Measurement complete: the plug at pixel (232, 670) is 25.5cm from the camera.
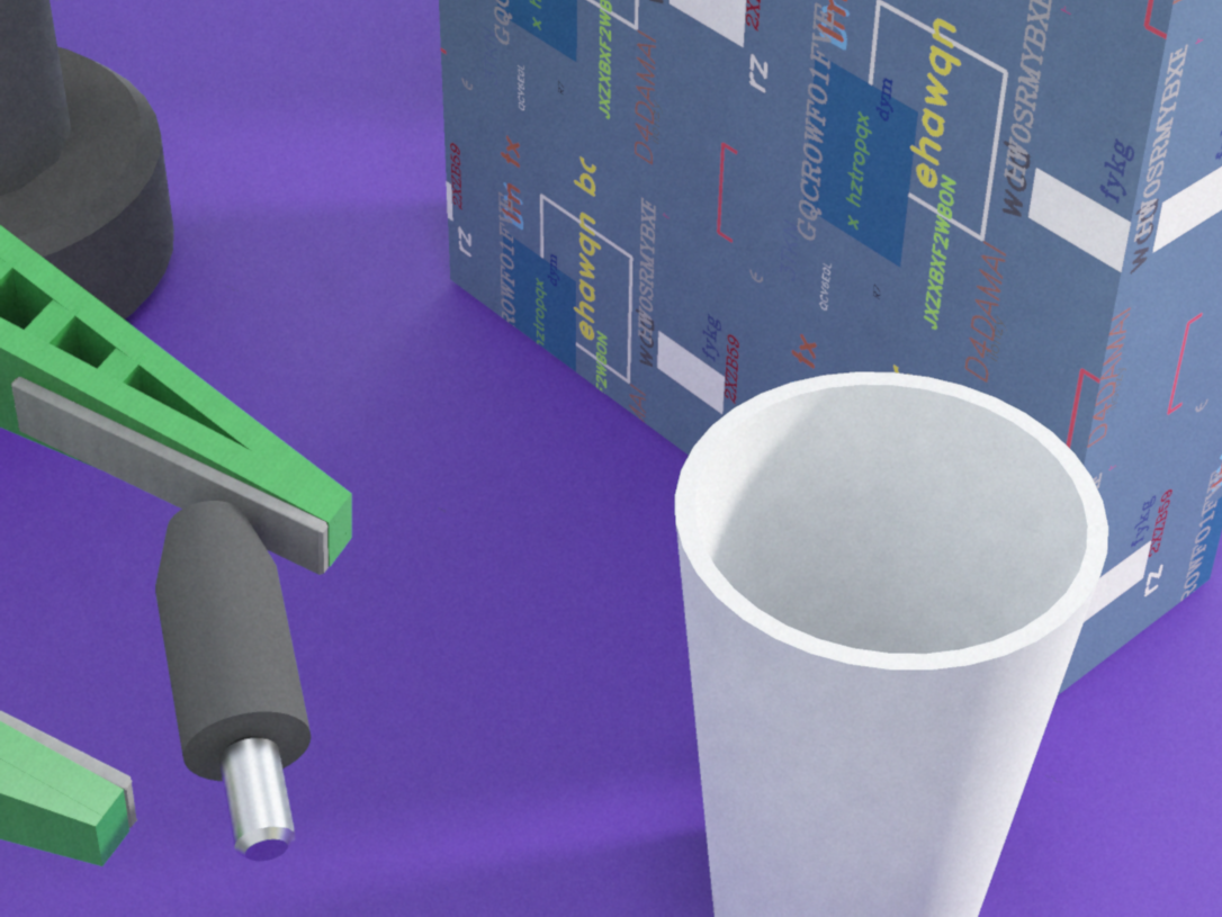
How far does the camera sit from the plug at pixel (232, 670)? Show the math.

Distance from the camera: about 25.5 cm (from the question)
No estimate is needed, so the answer is 25.5 cm.
